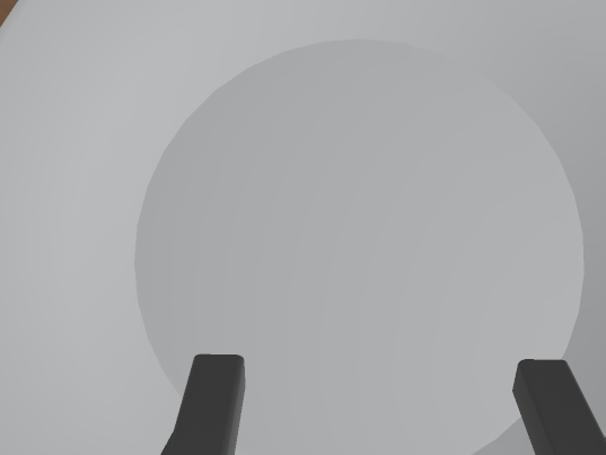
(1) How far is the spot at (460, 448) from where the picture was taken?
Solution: 21 cm
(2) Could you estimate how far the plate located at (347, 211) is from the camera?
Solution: 20 cm
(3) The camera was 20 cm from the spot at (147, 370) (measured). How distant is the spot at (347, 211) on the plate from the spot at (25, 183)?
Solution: 9 cm
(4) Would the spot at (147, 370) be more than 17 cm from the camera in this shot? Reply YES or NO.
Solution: YES
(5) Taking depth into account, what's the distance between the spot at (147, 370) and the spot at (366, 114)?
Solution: 10 cm
